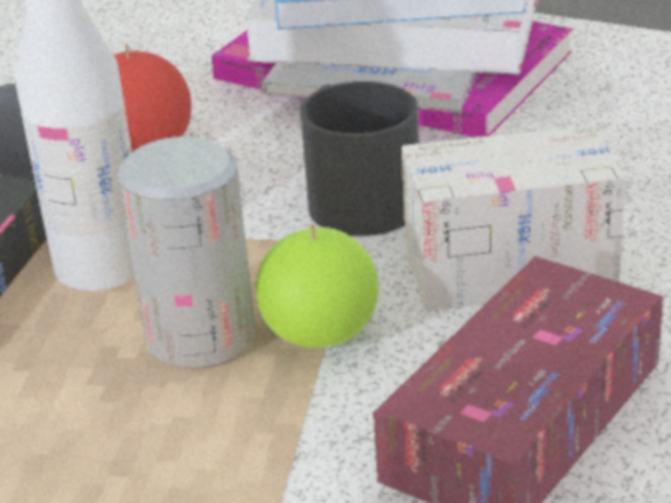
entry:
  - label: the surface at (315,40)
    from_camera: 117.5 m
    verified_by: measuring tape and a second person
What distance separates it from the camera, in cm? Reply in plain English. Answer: That 117.5 m doesn't fit this picture. I'd estimate 117.5 centimetres.
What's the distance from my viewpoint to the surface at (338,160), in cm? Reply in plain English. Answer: The camera is 100.5 centimetres from the surface at (338,160).
